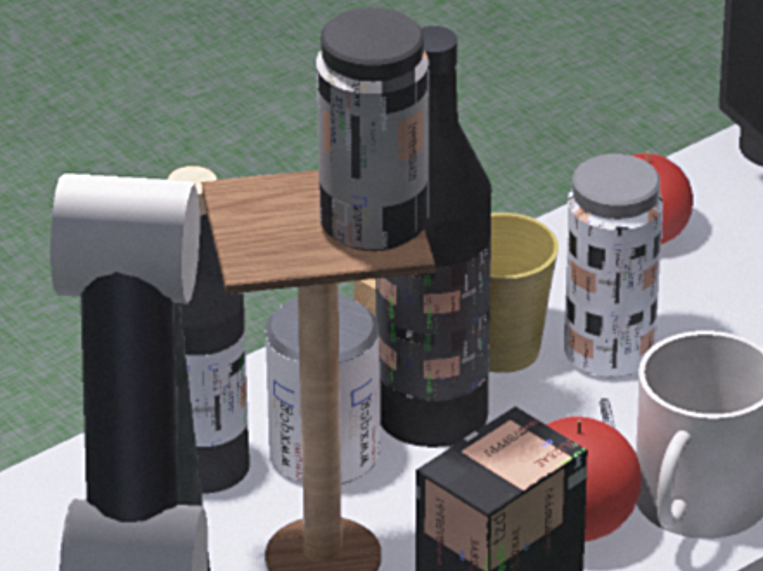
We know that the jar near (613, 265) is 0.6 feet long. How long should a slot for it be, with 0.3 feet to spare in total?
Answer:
0.9 feet.
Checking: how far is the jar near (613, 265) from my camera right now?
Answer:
Approx. 10.2 feet.
